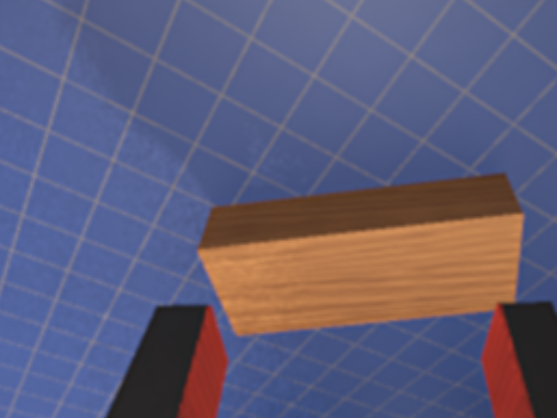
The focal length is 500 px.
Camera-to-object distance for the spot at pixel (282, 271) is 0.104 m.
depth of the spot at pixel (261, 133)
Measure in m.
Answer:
0.1 m.
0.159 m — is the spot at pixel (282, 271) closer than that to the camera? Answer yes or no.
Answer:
Yes.
